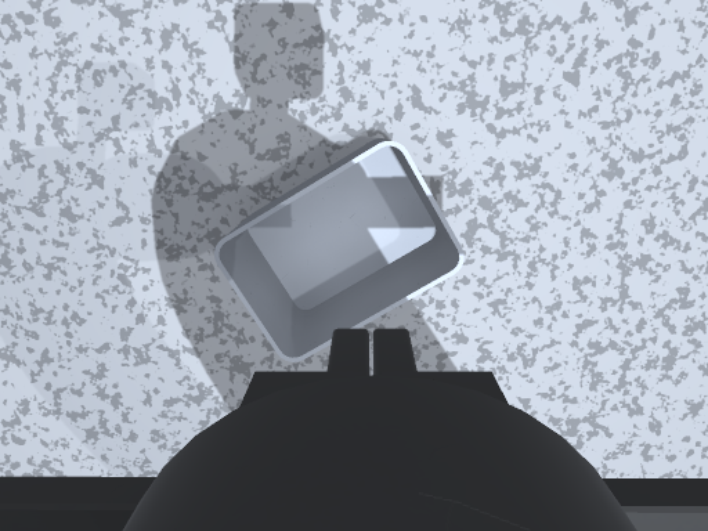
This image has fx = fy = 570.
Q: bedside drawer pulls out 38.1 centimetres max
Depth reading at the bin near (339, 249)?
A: approx. 38.7 centimetres
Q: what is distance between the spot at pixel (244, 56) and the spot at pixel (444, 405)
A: approx. 35.1 centimetres
